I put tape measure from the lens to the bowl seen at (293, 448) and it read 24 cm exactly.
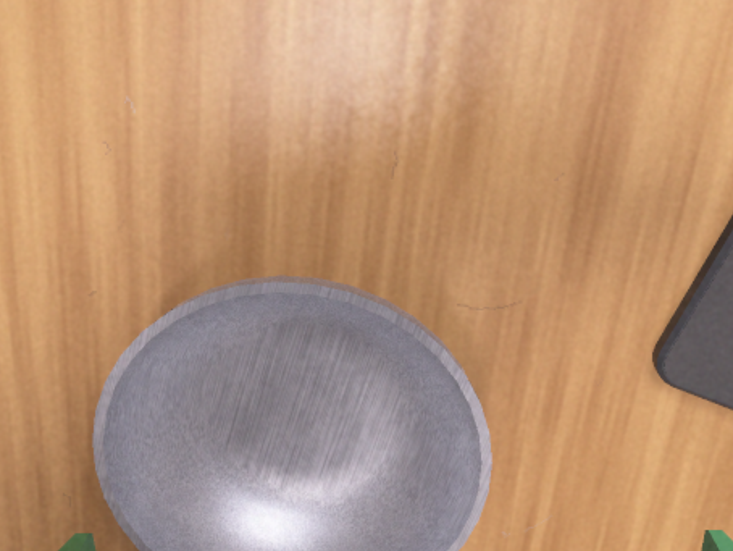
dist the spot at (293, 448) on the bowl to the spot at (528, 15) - 14 cm.
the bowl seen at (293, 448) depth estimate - 24 cm.
